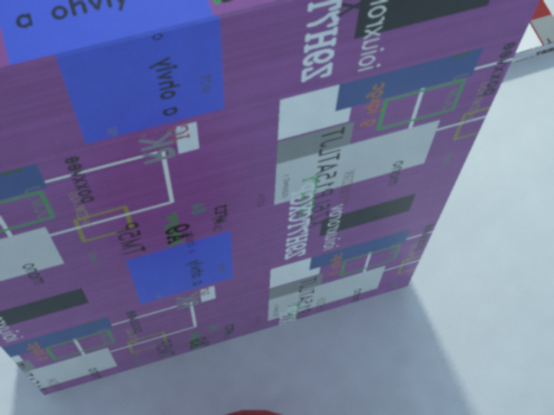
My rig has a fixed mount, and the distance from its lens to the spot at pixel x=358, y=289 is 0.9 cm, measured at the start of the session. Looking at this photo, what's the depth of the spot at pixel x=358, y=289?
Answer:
I think there's been a mix-up: it looks like 48.8 cm, not 0.9 cm.
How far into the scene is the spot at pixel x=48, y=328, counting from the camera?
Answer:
Roughly 39.5 cm
